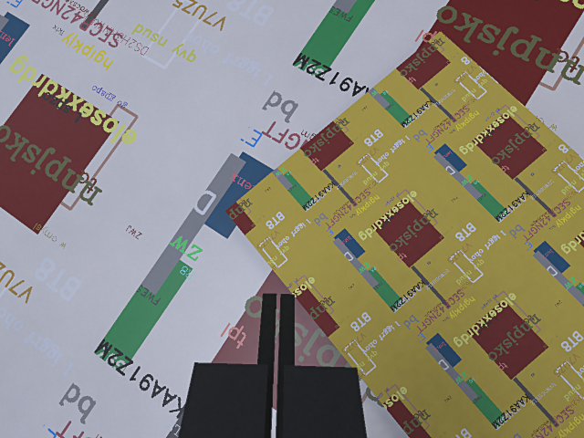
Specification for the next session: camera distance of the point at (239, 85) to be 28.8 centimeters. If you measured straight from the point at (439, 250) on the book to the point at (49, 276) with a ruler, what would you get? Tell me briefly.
About 22.1 centimeters, straight-line.
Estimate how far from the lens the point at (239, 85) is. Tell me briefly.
The point at (239, 85) sits about 32.4 centimeters away.
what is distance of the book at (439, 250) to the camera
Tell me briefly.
27.2 centimeters from the camera.
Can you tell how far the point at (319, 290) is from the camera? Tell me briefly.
27.7 centimeters from the camera.
